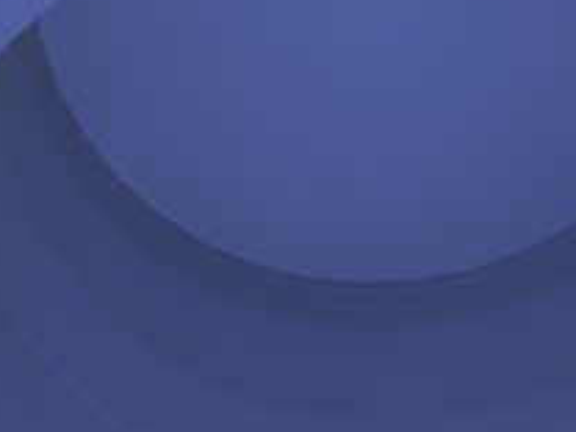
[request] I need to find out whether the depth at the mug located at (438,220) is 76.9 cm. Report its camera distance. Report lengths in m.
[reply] 0.185
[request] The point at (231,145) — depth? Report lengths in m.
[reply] 0.178
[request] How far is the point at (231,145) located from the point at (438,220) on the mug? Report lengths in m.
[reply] 0.03
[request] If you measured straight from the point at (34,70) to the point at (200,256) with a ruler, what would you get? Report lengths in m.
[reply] 0.035
